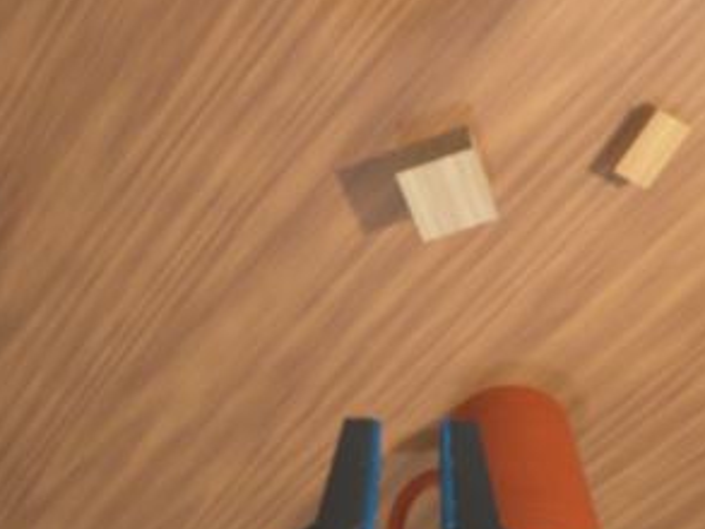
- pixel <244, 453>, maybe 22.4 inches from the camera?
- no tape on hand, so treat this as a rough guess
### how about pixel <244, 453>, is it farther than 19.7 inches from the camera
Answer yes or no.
no

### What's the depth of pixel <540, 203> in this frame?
about 11.8 inches

